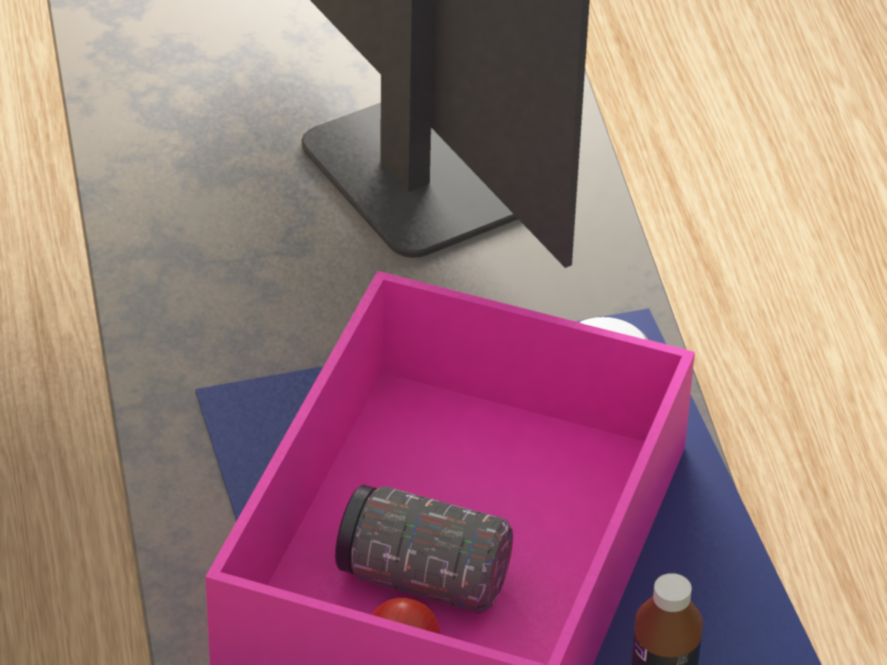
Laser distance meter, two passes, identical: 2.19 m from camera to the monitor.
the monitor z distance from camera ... 2.19 m
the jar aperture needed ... 0.06 m
